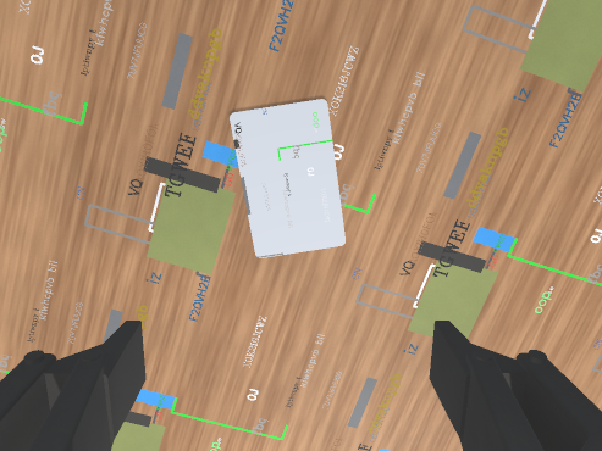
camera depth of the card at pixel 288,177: 250 mm
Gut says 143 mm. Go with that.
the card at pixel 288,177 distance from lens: 250 mm
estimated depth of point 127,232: 257 mm
